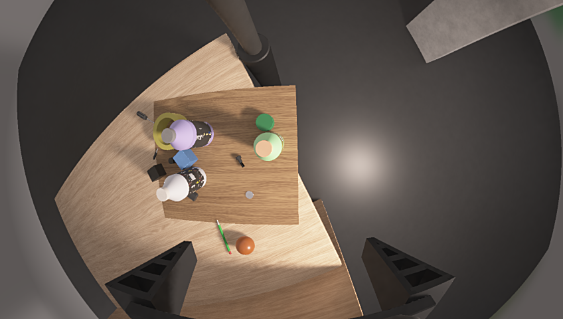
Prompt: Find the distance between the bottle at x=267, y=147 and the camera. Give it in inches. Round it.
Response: 14

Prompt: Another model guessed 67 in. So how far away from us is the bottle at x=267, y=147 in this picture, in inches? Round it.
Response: 14

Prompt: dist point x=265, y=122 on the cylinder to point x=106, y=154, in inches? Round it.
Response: 25

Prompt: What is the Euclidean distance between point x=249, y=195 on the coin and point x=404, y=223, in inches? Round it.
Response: 49

